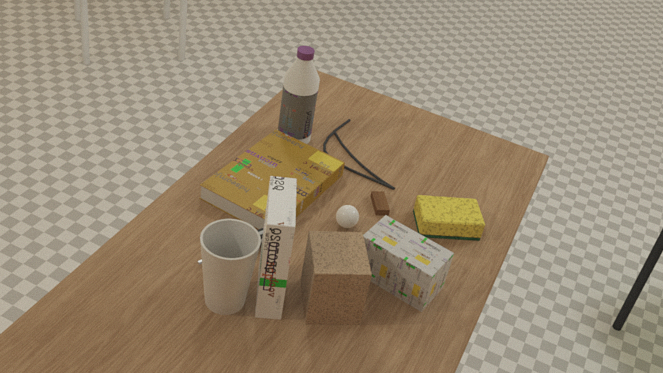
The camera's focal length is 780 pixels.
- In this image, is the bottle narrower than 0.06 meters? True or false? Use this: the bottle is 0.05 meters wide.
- true
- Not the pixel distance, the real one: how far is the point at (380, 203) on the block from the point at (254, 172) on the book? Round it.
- about 0.18 meters
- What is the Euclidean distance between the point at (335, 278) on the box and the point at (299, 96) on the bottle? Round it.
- about 0.35 meters
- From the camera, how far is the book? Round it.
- about 1.07 meters
